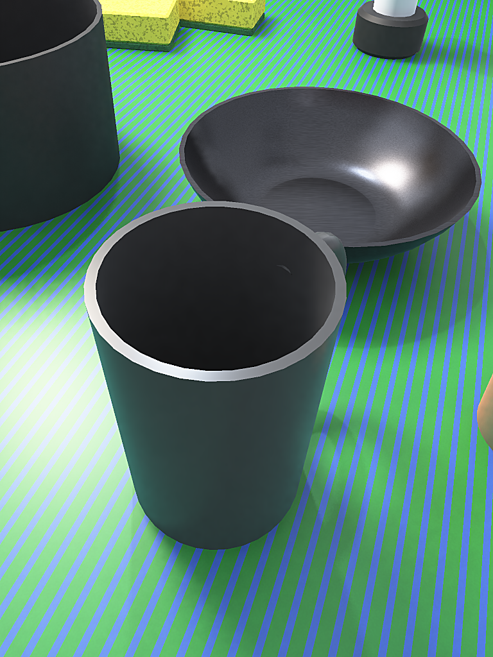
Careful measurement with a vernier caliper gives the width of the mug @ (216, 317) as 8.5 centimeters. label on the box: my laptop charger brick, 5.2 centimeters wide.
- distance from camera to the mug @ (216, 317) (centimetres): 25.9
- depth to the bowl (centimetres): 48.1
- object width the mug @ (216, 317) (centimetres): 8.5
